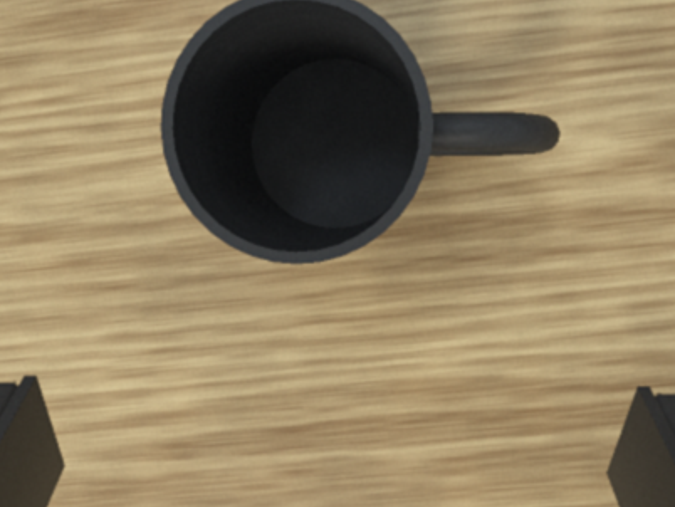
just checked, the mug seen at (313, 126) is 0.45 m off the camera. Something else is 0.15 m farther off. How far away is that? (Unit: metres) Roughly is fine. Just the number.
0.6
